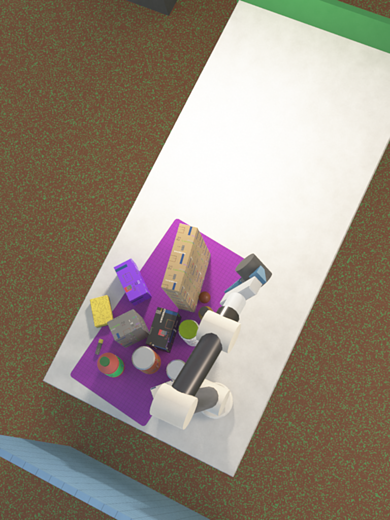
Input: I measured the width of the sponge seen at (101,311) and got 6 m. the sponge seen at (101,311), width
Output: That 6 m doesn't fit this picture. I'd estimate 6 centimetres.
